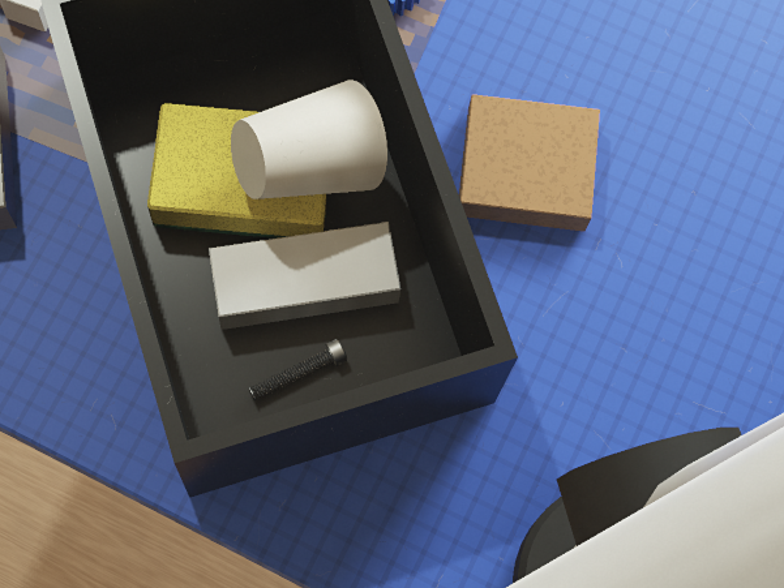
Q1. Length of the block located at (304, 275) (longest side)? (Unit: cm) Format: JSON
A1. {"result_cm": 11.4}

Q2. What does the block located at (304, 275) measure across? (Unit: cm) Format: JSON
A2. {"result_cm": 5.1}

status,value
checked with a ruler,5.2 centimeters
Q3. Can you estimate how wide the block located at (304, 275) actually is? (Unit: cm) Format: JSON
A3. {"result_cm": 5.2}

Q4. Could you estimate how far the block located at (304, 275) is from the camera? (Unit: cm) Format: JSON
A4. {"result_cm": 102.3}

